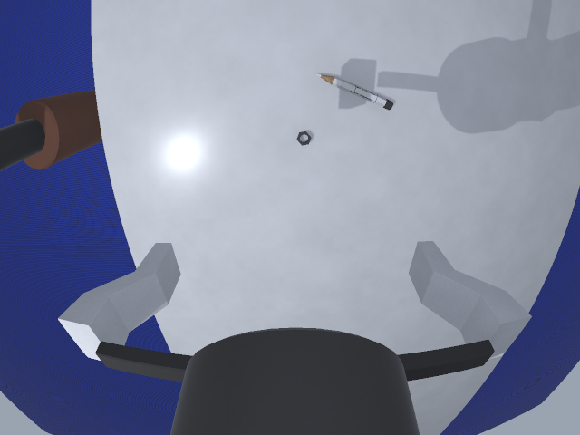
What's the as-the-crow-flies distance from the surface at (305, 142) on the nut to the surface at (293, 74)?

Somewhere around 2.8 inches.

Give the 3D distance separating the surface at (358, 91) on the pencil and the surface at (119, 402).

That's roughly 113.8 inches.

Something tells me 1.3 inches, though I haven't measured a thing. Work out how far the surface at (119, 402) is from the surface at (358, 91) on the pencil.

Estimated: 113.8 inches.

